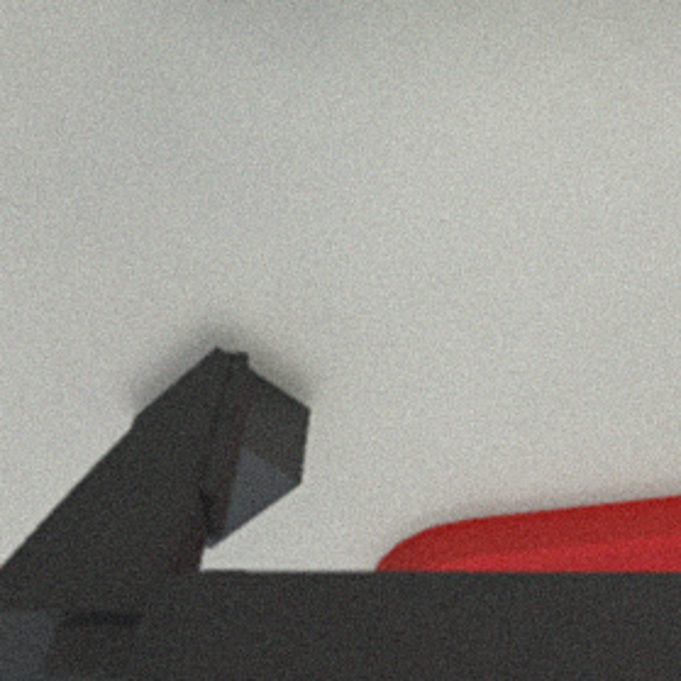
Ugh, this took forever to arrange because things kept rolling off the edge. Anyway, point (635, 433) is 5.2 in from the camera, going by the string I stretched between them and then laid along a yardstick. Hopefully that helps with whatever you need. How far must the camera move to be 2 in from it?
3.2 in.
